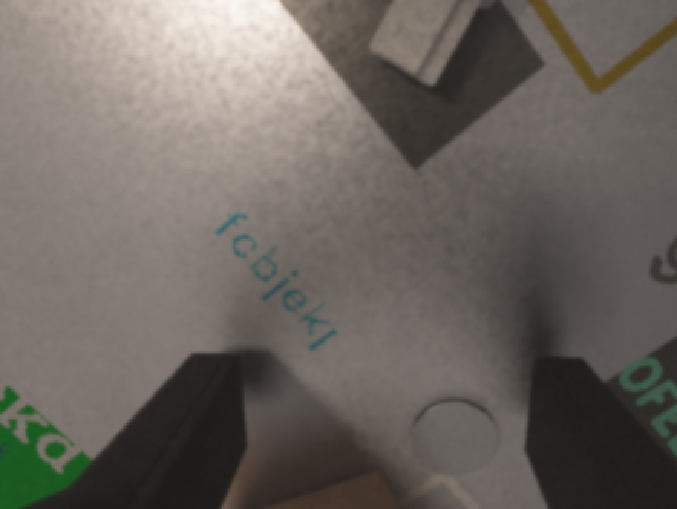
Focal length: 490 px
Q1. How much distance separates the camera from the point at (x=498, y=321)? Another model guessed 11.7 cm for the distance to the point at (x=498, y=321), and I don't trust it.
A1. ~9.6 cm

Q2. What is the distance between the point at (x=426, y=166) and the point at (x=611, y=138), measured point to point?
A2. ~3.4 cm

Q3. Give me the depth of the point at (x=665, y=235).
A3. ~8.7 cm

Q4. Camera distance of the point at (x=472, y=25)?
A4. ~8.1 cm

